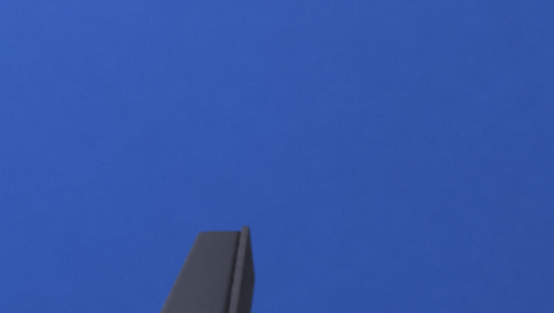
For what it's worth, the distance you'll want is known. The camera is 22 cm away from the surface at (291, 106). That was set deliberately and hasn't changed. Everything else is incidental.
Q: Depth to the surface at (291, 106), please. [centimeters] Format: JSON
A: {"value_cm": 22}
